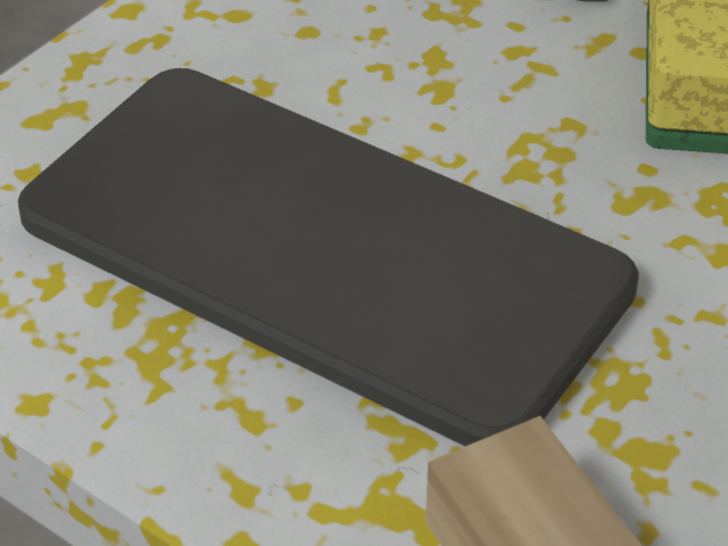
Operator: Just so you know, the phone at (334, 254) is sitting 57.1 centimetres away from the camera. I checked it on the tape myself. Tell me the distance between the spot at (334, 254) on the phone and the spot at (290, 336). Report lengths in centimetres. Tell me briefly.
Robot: I get 3.7cm.
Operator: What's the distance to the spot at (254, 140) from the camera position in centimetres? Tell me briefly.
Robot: Depth: 60.9cm.
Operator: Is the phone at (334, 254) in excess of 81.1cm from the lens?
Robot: no
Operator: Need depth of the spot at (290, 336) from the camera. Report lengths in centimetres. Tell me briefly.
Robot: That's 54.7cm.
